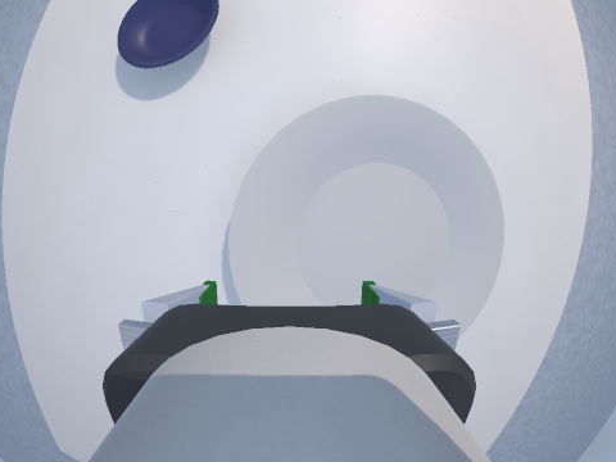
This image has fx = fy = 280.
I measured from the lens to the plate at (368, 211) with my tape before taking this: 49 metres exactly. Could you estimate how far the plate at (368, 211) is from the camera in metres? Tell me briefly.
Roughly 0.209 metres. The 49 metres figure must have the wrong number or unit.
